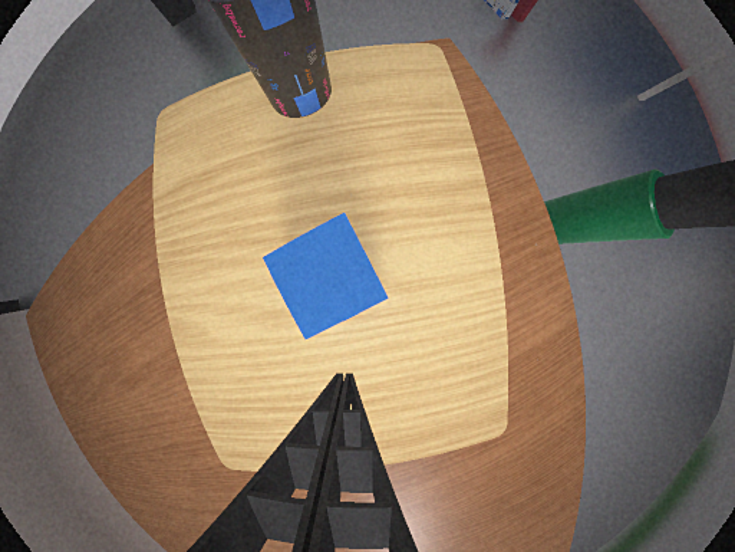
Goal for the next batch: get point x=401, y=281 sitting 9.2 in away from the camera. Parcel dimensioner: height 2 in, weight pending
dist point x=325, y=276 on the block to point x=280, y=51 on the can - 5.3 in
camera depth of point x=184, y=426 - 8.3 in
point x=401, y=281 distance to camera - 8 in
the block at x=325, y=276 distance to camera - 5.8 in
